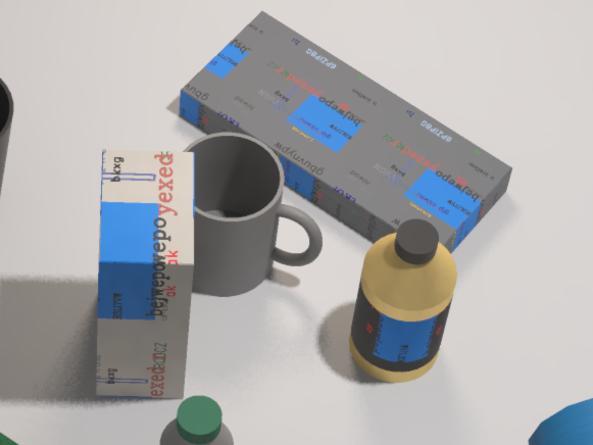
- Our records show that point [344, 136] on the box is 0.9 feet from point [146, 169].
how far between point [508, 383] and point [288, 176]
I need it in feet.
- 0.8 feet
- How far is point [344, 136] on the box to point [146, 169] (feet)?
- 0.9 feet
